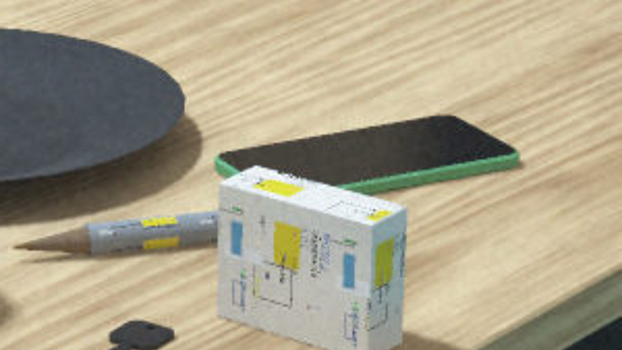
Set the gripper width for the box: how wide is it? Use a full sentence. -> In reality, the box is 0.09 metres wide.
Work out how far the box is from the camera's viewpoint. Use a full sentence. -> The distance from the camera to the box is 1.39 metres.
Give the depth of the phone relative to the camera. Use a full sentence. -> The depth of the phone is 1.62 metres.
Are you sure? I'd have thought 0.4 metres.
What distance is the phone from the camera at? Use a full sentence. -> The z-distance from the camera to the phone is 1.62 metres.
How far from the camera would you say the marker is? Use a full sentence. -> The camera is separated from the marker by 1.51 metres.
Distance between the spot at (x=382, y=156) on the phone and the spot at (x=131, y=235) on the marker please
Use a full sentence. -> A straight line from the spot at (x=382, y=156) on the phone to the spot at (x=131, y=235) on the marker would be 0.18 metres long.
